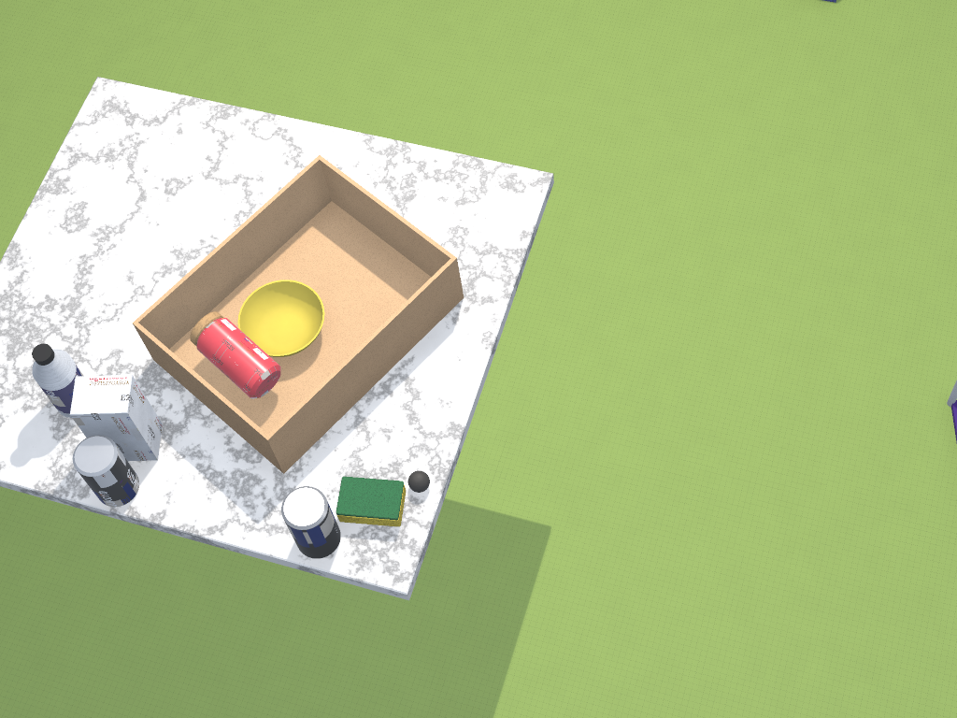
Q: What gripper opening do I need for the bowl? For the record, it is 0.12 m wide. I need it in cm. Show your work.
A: True span = 12.0 cm (your figure)
So the width is 12.0 cm.
